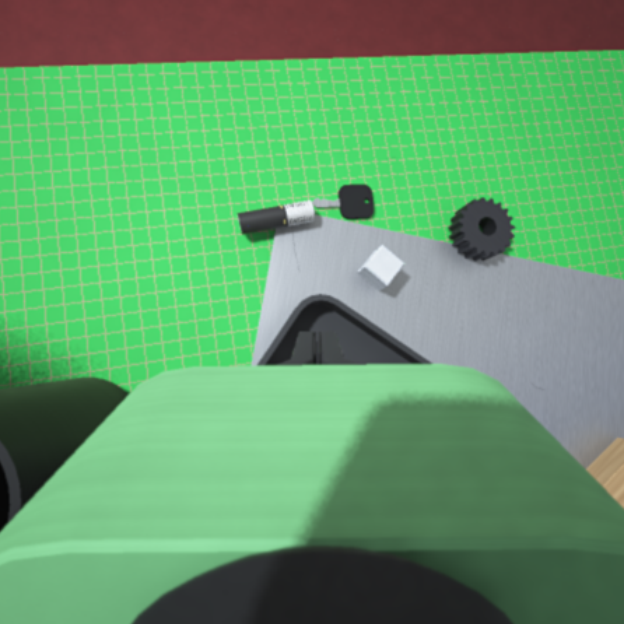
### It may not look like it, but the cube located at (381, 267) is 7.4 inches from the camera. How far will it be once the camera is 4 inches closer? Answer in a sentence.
That would be 3.4 inches.

